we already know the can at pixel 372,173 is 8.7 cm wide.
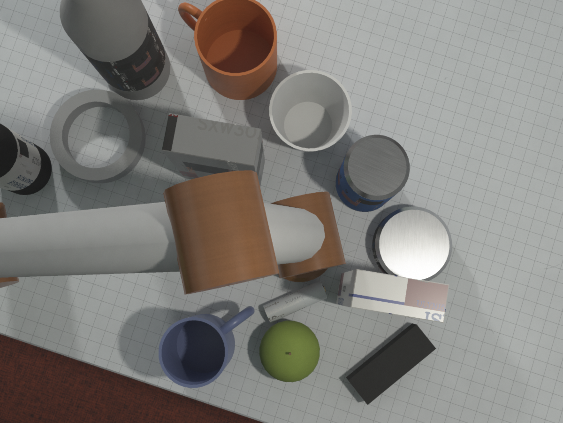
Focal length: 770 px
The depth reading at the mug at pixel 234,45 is 121.5 cm.
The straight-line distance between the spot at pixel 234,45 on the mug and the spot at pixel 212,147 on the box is 31.3 cm.
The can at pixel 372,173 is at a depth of 103.2 cm.
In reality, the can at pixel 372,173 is 8.7 cm wide.
